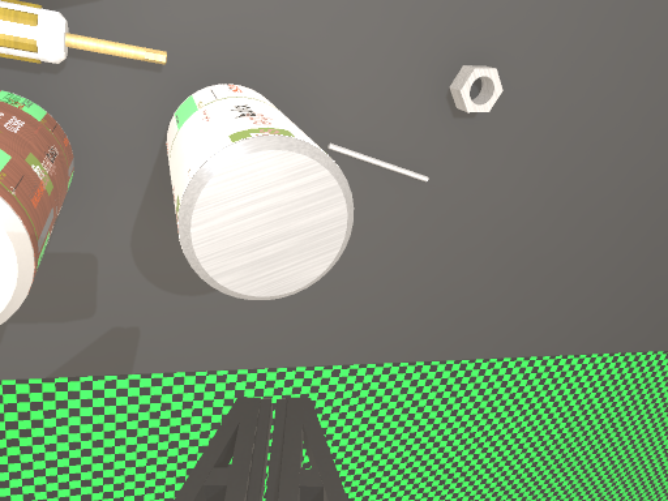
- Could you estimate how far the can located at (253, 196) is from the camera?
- roughly 18.3 centimetres
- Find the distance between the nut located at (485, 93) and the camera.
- roughly 32.4 centimetres
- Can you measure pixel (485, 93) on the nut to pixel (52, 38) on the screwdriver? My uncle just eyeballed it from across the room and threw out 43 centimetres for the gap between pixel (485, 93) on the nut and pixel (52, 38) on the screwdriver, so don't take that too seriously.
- roughly 23.8 centimetres
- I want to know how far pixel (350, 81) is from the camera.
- roughly 30.1 centimetres
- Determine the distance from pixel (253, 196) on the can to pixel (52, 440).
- roughly 114.5 centimetres
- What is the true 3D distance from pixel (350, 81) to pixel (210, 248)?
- roughly 15.9 centimetres
